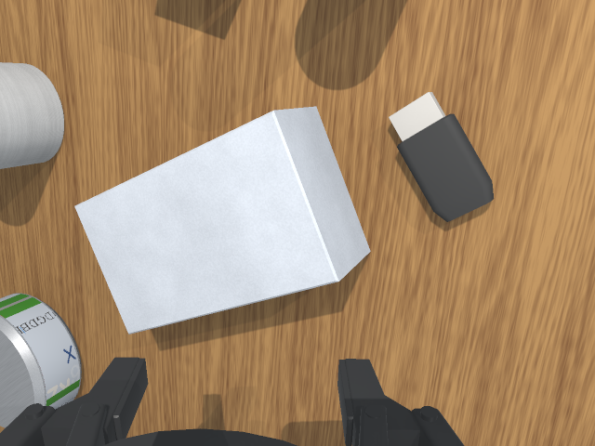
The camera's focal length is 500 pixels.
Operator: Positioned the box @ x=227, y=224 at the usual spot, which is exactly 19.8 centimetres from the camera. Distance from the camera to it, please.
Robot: 19.8 centimetres.
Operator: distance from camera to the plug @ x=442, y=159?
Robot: 18.5 centimetres.
